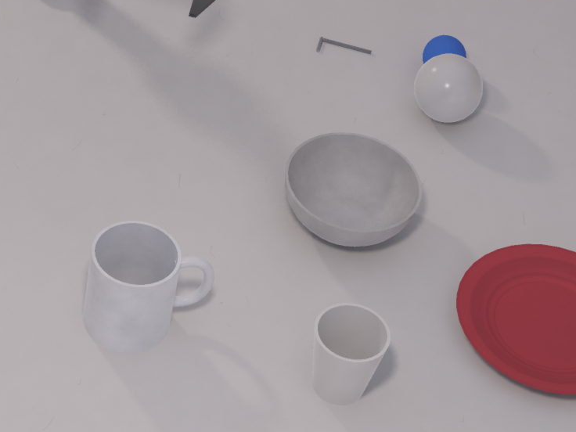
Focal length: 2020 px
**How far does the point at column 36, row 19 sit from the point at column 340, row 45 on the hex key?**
0.33 meters

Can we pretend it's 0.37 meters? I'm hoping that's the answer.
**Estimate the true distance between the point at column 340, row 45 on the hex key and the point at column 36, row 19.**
0.33 meters

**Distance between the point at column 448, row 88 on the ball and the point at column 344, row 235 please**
0.24 meters

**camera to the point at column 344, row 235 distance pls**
1.93 meters

